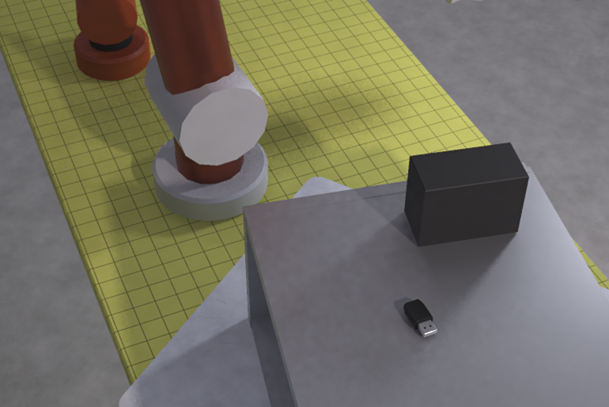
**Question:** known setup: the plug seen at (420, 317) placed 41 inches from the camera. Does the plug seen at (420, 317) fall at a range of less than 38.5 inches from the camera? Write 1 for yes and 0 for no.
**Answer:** 0

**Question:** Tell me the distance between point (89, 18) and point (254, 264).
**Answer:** 22.3 inches

